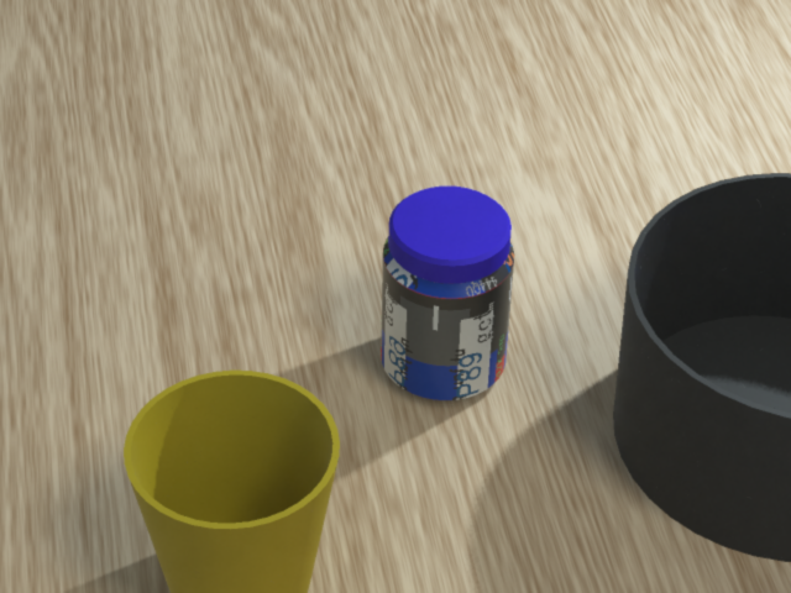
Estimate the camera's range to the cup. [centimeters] 83.9 cm
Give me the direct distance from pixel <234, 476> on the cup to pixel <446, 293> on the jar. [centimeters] 13.1 cm
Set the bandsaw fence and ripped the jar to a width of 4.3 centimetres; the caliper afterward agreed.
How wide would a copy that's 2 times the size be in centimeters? 8.6 cm
